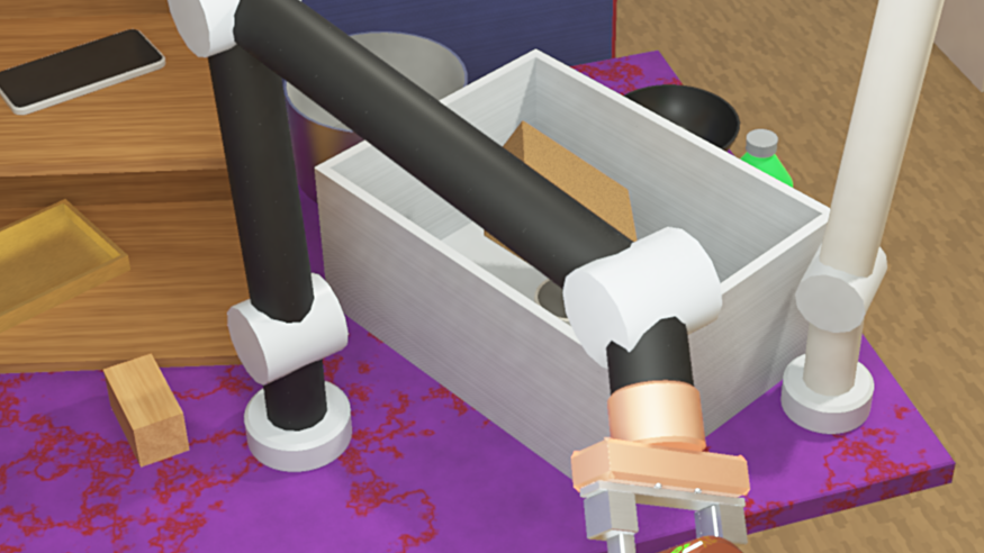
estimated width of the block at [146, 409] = 5 centimetres
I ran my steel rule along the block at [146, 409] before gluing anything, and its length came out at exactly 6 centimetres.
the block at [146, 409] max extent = 6 centimetres
